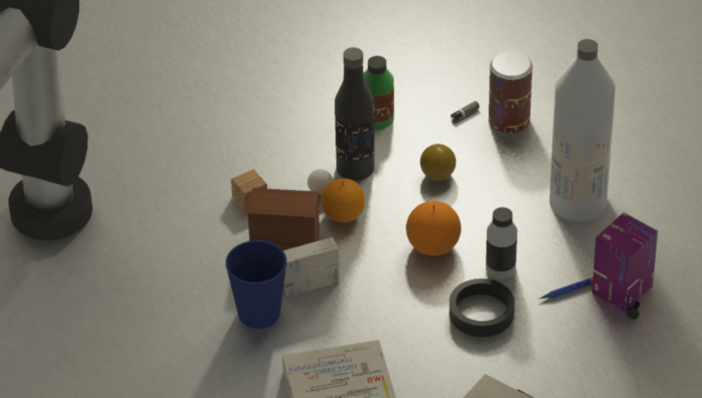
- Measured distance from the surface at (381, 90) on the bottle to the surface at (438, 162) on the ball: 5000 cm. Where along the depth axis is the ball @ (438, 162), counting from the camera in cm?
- Close to 389 cm.
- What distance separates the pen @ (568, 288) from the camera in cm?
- 375 cm or so.
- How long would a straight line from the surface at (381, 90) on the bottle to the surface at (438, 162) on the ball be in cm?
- Roughly 16 cm. The 5000 cm figure must have the wrong number or unit.
